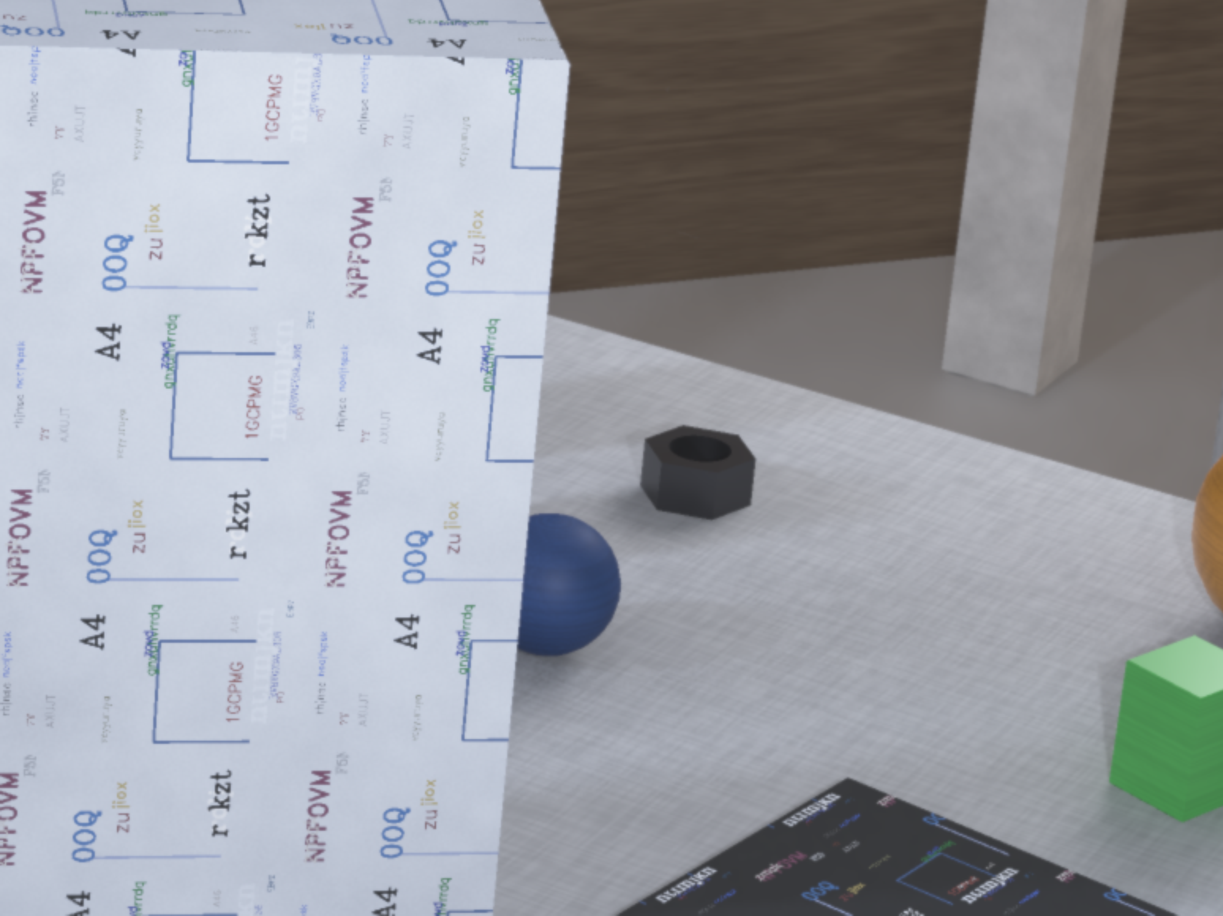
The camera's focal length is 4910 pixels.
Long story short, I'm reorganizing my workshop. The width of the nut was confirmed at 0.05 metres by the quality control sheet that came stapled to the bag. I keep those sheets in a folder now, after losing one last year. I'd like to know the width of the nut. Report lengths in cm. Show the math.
Real span = 5.0 cm (from the question)
No estimate is needed, so the answer is 5.0 cm.
